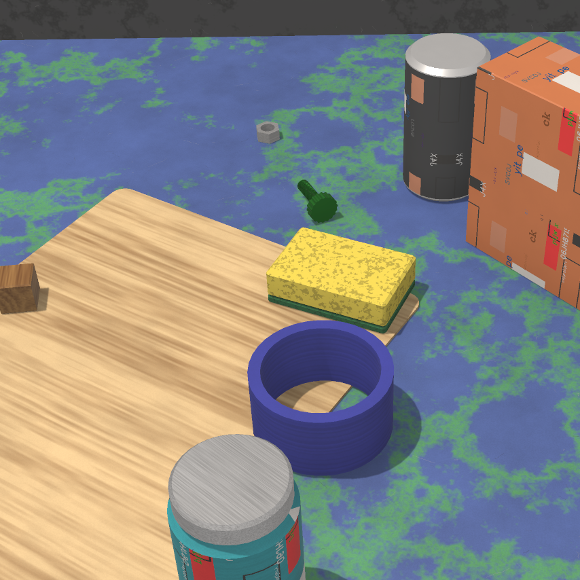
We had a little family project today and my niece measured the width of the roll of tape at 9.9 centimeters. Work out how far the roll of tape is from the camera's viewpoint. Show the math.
True span ≈ 9.9 cm (your figure)
Edges: (250, 397), (392, 397)
Span in pixels = 392 - 250 = 142 px
Focal length ≈ 1120 px
Depth = focal length · true span / span in pixels = 1120 · 9.9 / 142 = 78.1 cm
